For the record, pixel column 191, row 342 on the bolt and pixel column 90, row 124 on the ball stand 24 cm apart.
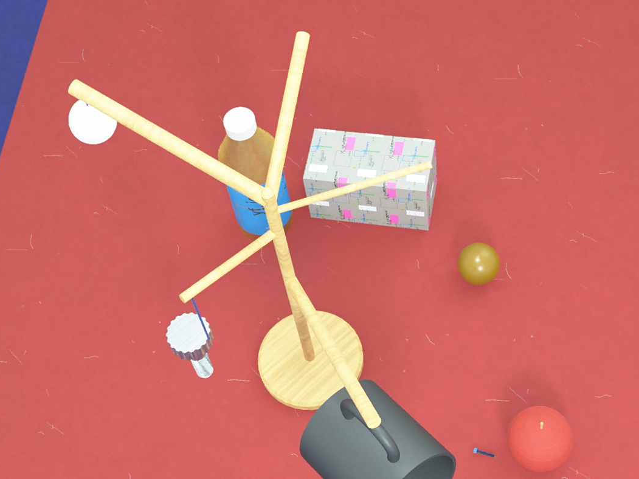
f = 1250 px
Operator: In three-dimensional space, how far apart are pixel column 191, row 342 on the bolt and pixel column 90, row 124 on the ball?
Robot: From pixel column 191, row 342 on the bolt to pixel column 90, row 124 on the ball it is 24 cm.
